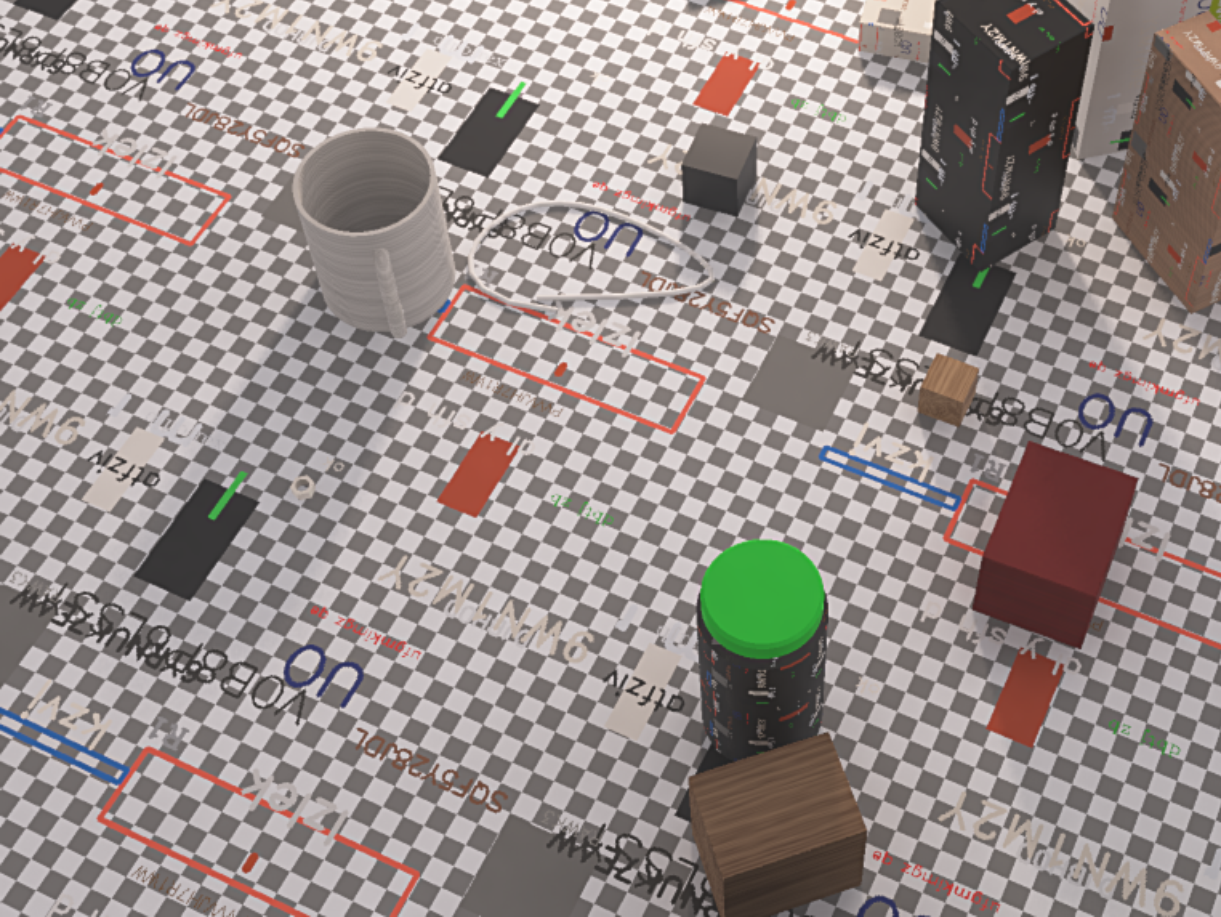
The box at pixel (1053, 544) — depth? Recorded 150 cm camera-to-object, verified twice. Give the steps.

Depth = 150.0 cm, as given
So the depth is 150.0 cm.
